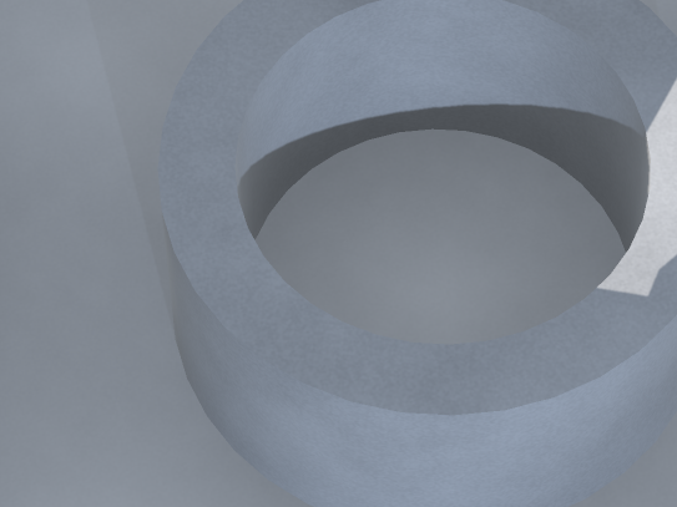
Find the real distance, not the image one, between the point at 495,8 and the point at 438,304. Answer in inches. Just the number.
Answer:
2.4
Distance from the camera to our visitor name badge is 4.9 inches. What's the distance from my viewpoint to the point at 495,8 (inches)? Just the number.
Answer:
25
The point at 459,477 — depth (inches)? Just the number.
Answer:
24
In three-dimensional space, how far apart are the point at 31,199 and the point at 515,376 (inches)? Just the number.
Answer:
4.9
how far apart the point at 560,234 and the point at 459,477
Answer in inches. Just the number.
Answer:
2.9
